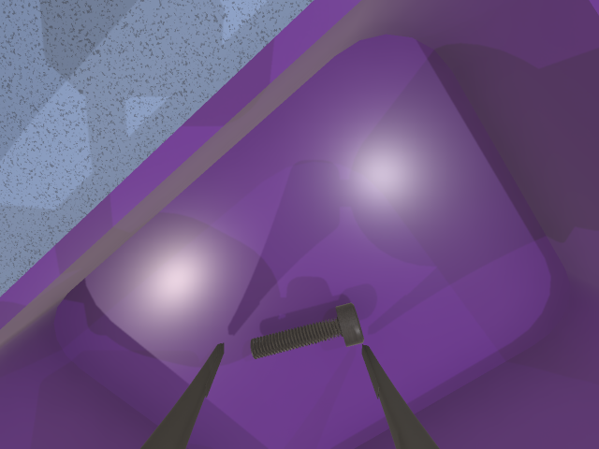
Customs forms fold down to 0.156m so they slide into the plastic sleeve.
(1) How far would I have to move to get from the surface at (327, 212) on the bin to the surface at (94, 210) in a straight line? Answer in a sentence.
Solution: It's about 0.106m.
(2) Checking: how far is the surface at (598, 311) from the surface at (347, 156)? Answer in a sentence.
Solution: It's about 0.165m.
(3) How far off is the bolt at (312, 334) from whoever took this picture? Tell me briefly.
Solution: Maybe 0.166m.
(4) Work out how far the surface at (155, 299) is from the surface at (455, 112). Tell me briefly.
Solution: Roughly 0.194m.
